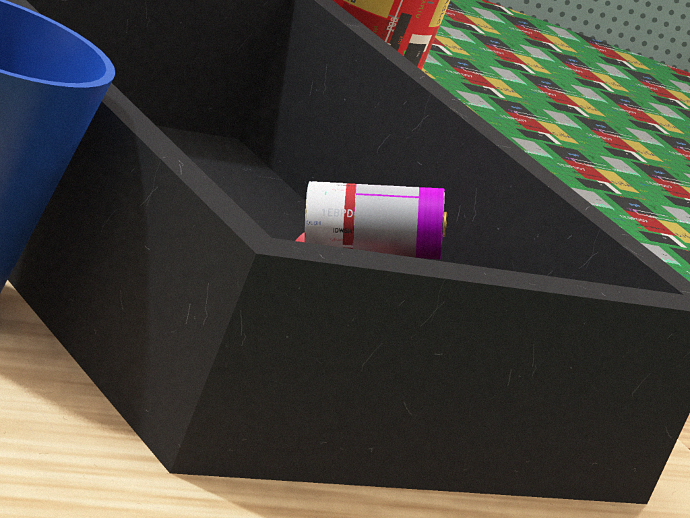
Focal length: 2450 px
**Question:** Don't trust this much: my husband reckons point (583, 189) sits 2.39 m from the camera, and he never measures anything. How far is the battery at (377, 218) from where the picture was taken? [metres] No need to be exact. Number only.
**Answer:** 0.89

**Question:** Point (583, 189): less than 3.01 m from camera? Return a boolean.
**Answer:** False

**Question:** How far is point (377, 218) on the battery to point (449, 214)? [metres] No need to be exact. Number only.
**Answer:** 0.06

